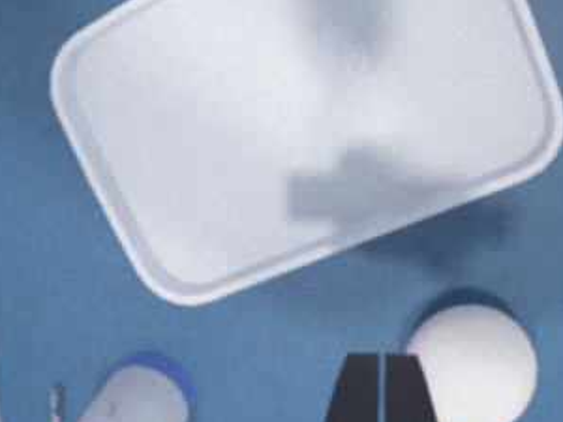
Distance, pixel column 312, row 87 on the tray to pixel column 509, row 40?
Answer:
0.081 m.
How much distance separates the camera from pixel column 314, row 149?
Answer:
0.24 m.
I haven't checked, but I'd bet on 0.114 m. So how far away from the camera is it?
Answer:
0.24 m.
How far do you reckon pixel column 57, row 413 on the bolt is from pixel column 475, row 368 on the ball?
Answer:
0.239 m.
